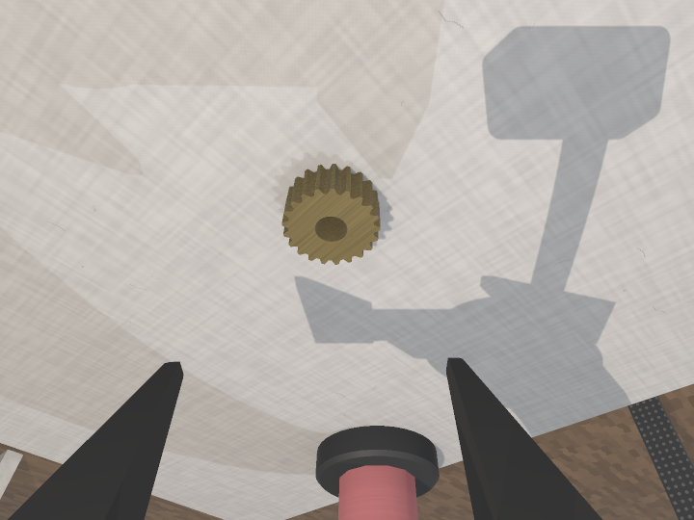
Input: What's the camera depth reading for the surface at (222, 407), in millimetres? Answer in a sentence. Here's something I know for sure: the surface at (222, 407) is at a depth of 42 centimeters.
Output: The camera is 420 mm from the surface at (222, 407).
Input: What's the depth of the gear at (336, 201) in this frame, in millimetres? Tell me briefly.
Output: 237 mm from the camera.
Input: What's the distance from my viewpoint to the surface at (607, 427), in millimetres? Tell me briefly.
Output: Depth: 2723 mm.
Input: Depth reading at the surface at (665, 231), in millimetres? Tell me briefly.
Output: 274 mm from the camera.
